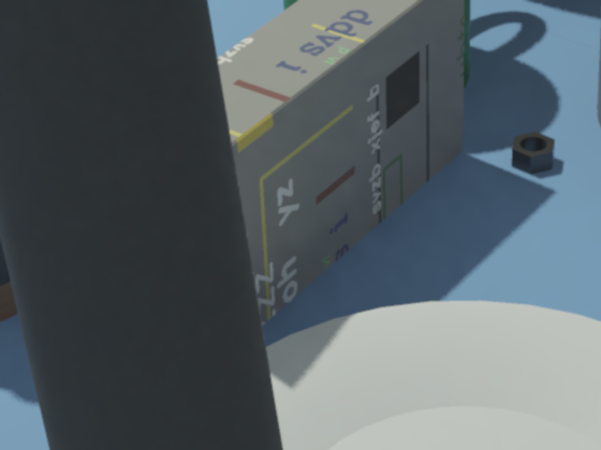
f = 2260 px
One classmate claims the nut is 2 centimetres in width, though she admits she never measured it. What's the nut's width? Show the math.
Depth ≈ 88.0 cm
Edges: (512, 153), (554, 153)
Span in the image = 554 - 512 = 42 px
Real span = depth · span in the image / focal length = 88.0 · 42 / 2260 = 1.6 cm
